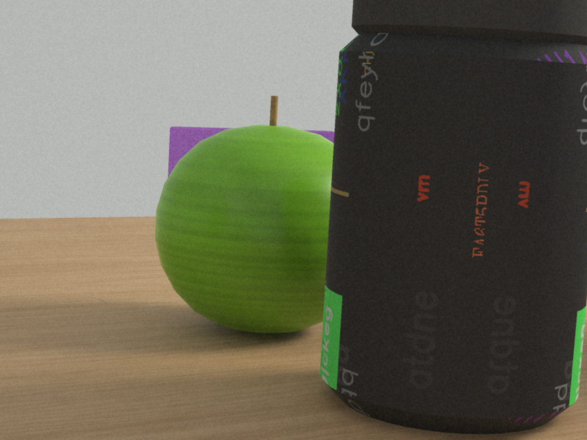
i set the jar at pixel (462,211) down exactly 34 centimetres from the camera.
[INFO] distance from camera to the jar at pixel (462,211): 34 centimetres
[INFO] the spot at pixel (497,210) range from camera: 34 centimetres
